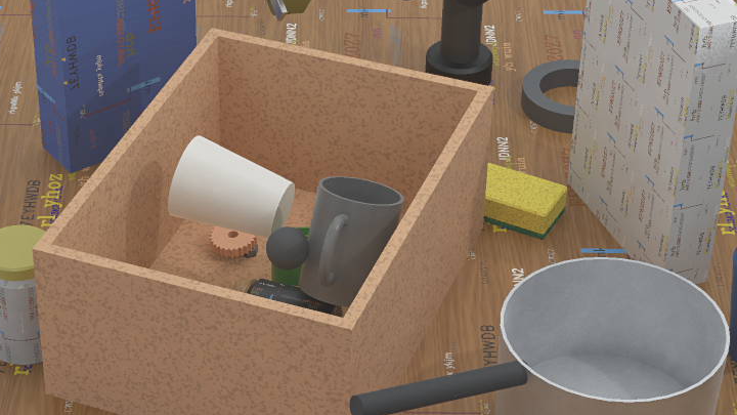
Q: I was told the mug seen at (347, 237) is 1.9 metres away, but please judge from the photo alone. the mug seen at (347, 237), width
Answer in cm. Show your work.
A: Depth ≈ 188.3 cm
Endpoints: (308, 234), (382, 248)
Size in the image = sqrt((382 - 308)^2 + (248 - 234)^2) = 75 px
Focal length ≈ 2070 px
True size = depth * size in the image / focal length = 188.3 * 75 / 2070 = 6.8 cm
